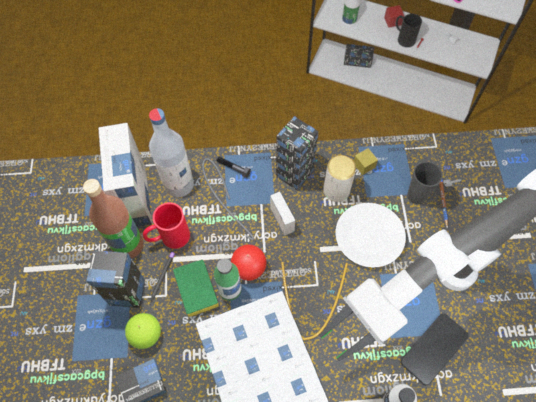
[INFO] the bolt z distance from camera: 140 cm
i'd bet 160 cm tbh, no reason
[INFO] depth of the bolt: 140 cm
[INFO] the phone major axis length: 15 cm
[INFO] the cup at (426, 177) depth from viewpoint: 134 cm
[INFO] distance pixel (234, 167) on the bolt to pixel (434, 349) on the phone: 64 cm
